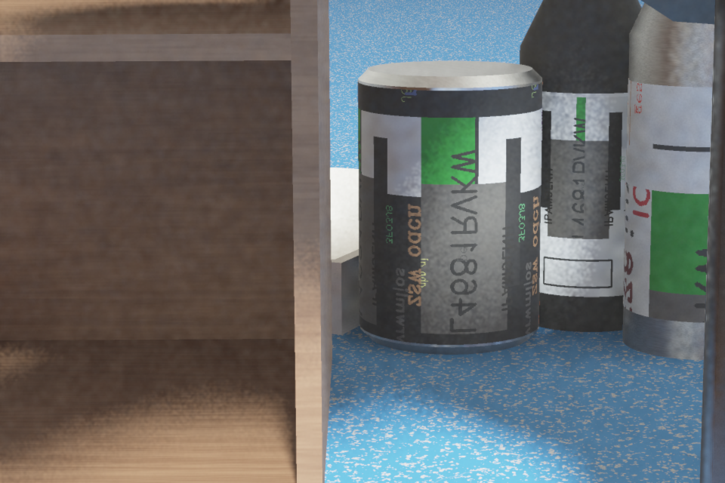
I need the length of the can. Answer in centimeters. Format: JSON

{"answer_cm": 12}

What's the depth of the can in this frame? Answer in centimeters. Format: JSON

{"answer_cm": 68.3}

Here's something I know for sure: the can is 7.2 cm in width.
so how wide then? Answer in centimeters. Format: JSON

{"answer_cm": 7.2}

